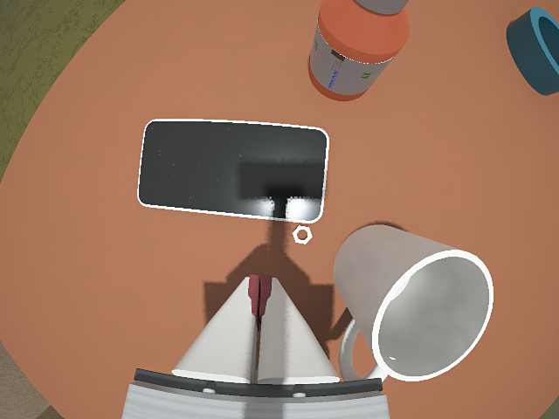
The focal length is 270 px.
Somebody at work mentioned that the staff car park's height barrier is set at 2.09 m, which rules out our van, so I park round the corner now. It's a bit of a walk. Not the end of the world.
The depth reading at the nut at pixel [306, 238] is 0.2 m.
